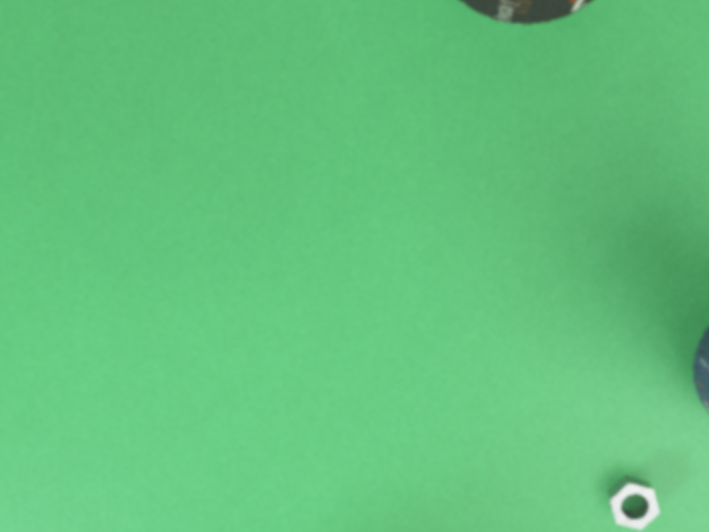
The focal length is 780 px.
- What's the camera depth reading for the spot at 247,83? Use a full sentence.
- In camera coordinates, the spot at 247,83 has a depth of 289 mm.
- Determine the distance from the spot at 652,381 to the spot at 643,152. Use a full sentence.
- The distance from the spot at 652,381 to the spot at 643,152 is 84 mm.
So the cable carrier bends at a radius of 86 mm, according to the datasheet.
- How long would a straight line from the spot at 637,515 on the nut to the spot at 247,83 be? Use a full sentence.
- Measured point to point, the spot at 637,515 on the nut and the spot at 247,83 are 215 mm apart.
